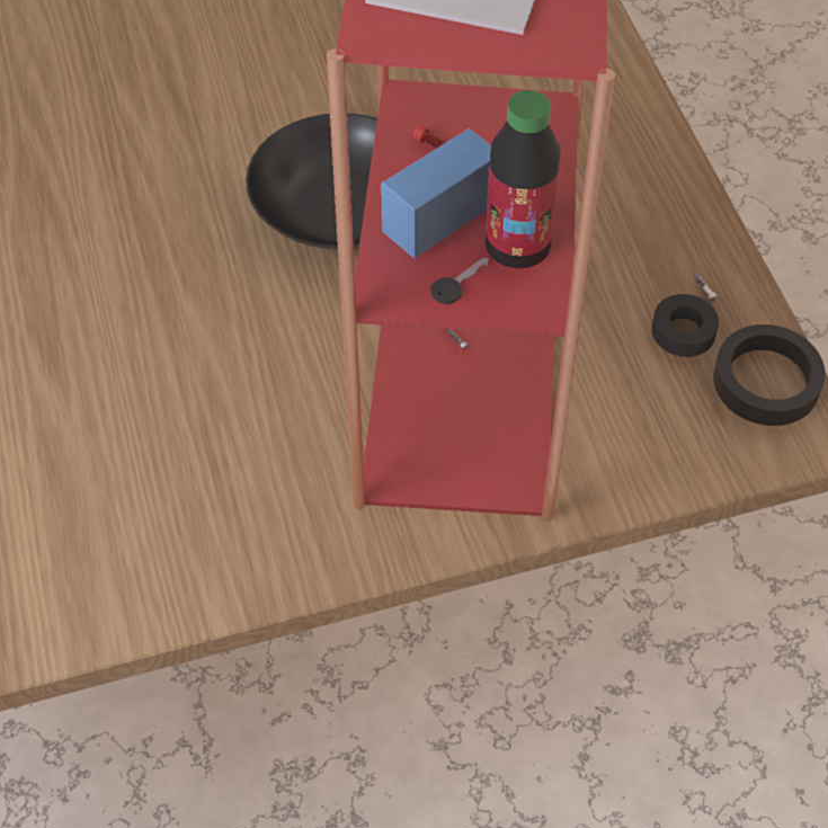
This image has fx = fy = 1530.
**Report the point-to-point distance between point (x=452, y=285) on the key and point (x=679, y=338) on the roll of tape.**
0.361 m.

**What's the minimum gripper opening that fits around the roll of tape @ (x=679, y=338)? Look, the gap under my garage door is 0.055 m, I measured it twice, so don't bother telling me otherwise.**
0.06 m.

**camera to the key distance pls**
1.154 m.

